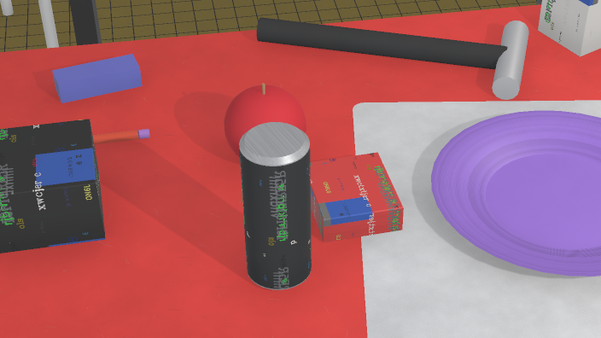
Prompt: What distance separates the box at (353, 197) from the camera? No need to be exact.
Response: The camera depth at the box at (353, 197) is 0.97 metres.

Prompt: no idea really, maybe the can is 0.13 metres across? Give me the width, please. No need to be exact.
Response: The can has a width of 0.05 metres.

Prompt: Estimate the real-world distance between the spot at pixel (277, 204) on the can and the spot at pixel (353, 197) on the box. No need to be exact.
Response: The 3D distance between the spot at pixel (277, 204) on the can and the spot at pixel (353, 197) on the box comes to 0.13 metres.

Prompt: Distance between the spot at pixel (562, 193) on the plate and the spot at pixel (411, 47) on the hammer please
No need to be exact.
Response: Measured in 3D, the distance from the spot at pixel (562, 193) on the plate to the spot at pixel (411, 47) on the hammer is 0.25 metres.

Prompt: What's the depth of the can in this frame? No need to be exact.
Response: Seen from the camera, the can lies at a depth of 0.86 metres.

